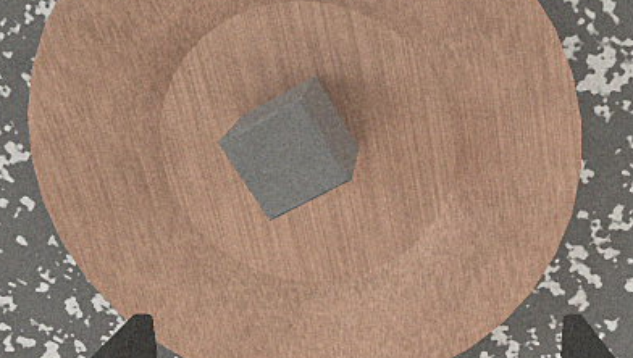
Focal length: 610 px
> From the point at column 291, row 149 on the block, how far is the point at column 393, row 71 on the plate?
47 mm
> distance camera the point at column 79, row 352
280 mm
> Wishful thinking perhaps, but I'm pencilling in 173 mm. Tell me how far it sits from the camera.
280 mm
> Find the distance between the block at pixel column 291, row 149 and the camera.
191 mm
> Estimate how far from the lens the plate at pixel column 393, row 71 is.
208 mm
